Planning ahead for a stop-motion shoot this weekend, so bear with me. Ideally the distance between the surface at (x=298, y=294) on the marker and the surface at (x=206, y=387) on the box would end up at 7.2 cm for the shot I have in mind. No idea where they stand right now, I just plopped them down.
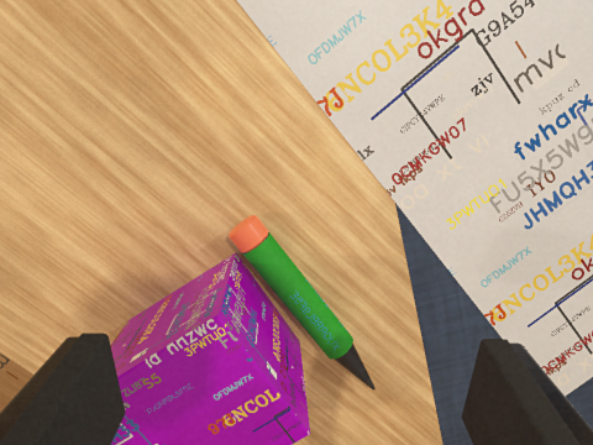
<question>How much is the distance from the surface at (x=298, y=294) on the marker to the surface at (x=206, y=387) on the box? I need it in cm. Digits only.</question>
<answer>6.3</answer>
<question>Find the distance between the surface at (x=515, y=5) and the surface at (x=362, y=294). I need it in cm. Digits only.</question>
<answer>15.2</answer>
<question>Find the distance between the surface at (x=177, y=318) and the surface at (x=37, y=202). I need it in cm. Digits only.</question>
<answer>9.2</answer>
